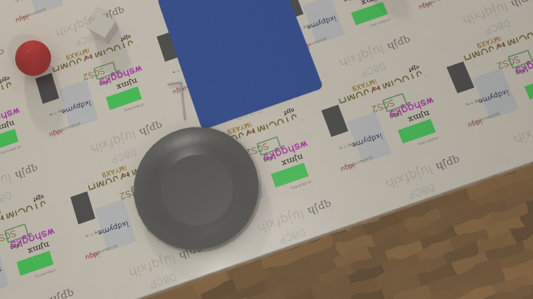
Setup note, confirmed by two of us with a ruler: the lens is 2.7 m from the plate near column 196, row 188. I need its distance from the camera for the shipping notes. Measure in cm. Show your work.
Depth = 270.0 cm (given)
There's nothing to calculate: the depth is 270.0 cm.
